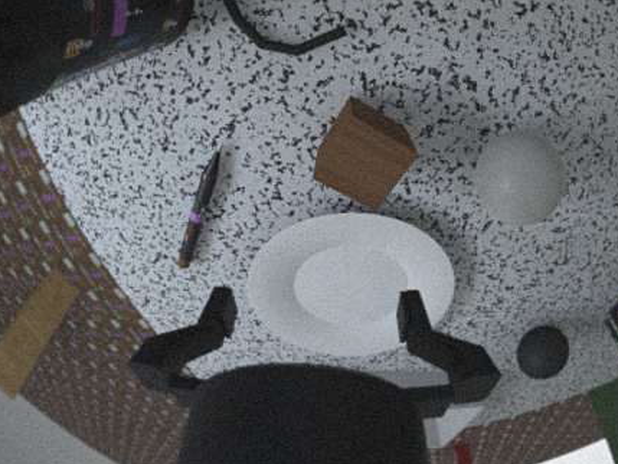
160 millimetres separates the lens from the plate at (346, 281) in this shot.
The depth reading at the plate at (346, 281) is 160 millimetres.
